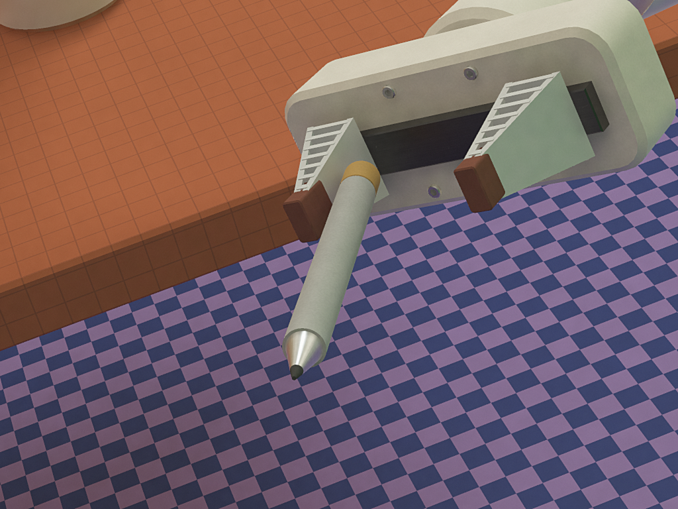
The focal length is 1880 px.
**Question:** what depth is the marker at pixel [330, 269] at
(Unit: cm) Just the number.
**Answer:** 55.5

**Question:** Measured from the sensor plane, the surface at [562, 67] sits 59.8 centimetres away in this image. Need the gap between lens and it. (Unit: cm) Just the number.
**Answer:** 59.8

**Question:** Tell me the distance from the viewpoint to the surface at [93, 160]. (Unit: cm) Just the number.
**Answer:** 83.9

